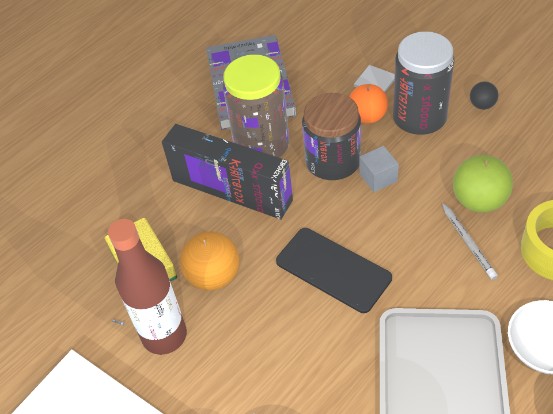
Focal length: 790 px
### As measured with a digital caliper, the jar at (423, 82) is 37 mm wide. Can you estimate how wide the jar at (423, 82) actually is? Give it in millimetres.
37

